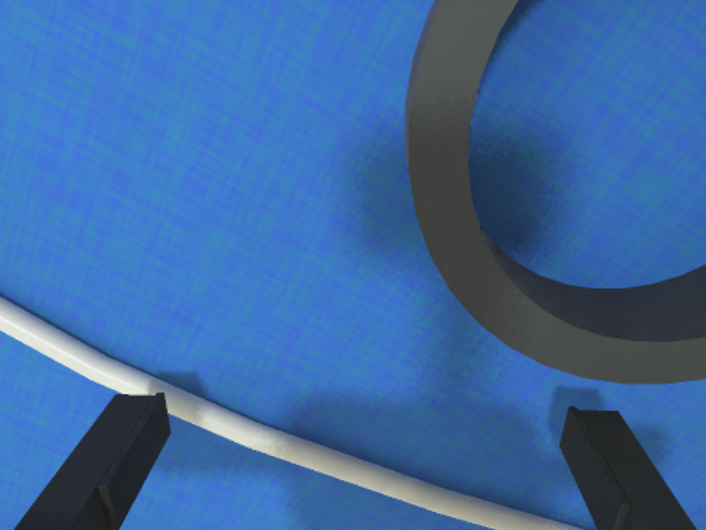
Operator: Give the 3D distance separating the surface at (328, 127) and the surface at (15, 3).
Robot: 64 mm
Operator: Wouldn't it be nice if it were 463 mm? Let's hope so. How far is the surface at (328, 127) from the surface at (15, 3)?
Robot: 64 mm
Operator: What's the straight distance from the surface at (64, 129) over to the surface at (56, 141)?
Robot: 3 mm
